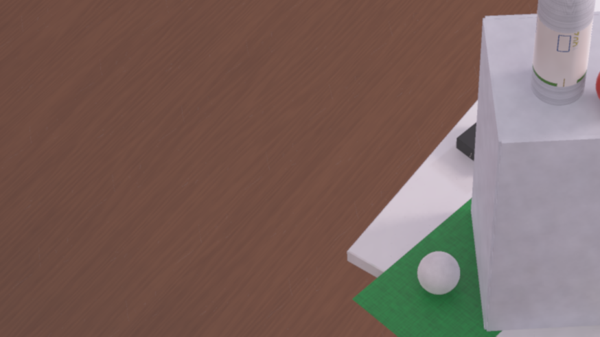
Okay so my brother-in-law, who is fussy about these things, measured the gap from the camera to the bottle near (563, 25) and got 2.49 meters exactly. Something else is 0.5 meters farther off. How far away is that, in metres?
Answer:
2.99 meters.
